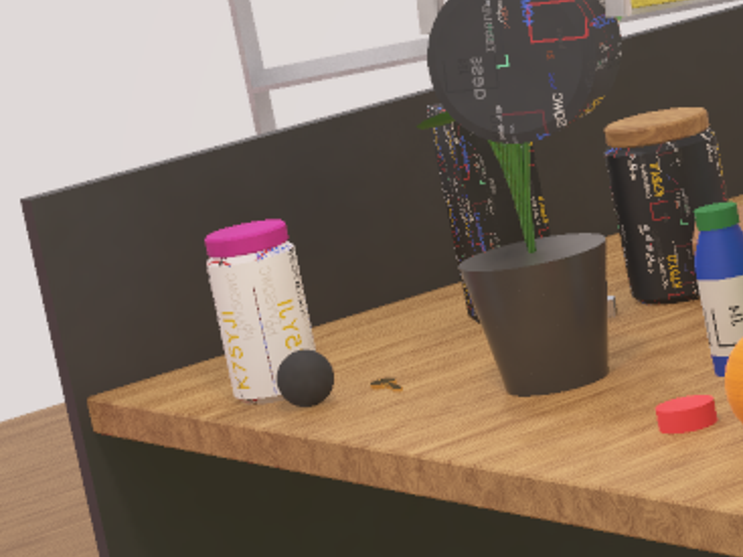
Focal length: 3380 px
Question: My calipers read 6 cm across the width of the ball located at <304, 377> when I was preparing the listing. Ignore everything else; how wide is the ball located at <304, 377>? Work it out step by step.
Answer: True size ~ 6.0 cm (as stated)
So the width is 6.0 cm.
